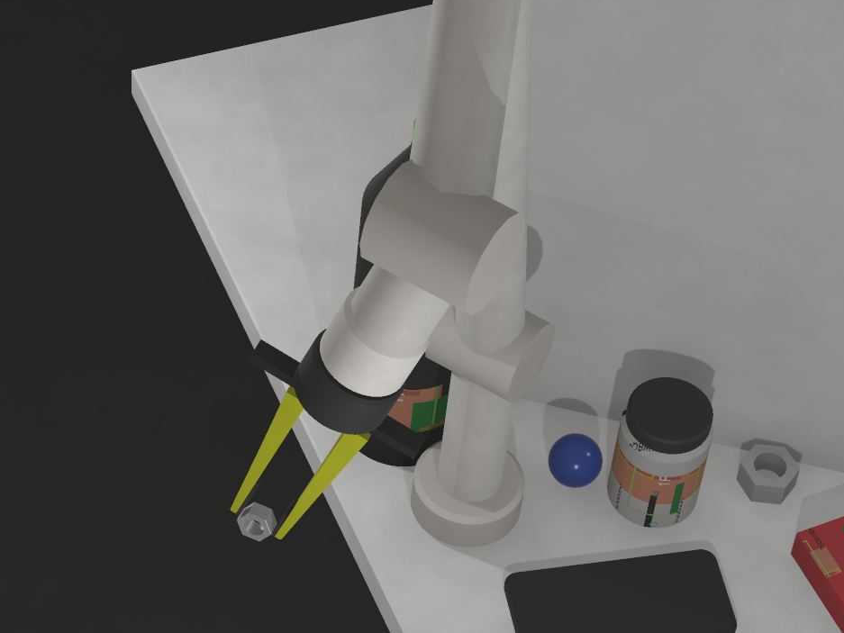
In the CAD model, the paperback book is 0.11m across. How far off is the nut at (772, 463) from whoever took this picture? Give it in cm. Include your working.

Physical size ≈ 4.3 cm
Endpoints: (739, 470), (796, 477)
Size in pixels = √((796 - 739)² + (477 - 470)²) = 57 px
Focal length ≈ 2960 px
Distance = focal length × physical size / size in pixels = 2960 × 4.3 / 57 = 223.3 cm
